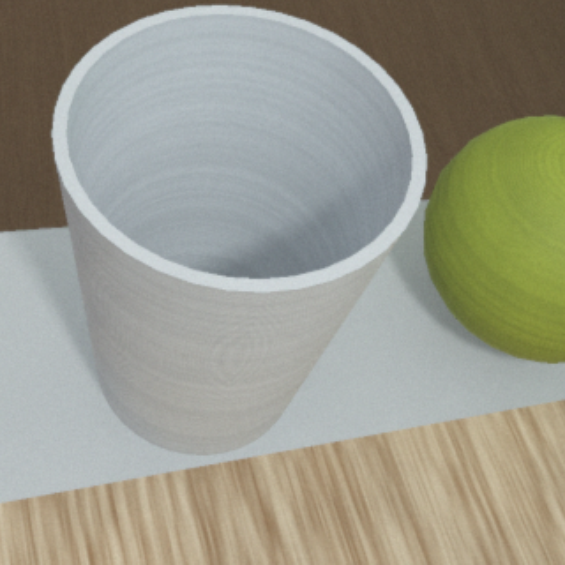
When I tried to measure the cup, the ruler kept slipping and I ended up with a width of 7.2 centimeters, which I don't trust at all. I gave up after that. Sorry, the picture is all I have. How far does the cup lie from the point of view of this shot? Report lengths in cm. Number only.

30.4

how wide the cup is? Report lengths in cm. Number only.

7.7

